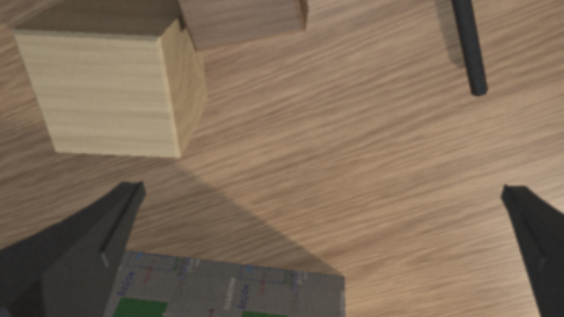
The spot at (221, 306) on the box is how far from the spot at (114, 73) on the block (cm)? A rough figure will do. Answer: 15 centimetres
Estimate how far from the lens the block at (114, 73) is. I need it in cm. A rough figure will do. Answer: 16 centimetres
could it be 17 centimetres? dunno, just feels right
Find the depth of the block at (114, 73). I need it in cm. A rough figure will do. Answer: 16 centimetres
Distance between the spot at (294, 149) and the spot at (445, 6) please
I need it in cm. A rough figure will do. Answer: 10 centimetres
